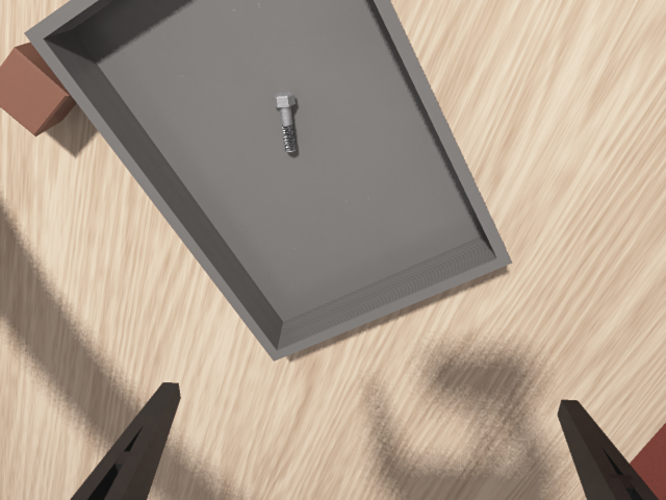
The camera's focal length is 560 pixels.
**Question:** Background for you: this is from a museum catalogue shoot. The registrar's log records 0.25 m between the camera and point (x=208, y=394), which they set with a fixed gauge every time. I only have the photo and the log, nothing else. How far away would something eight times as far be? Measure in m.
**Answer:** 2

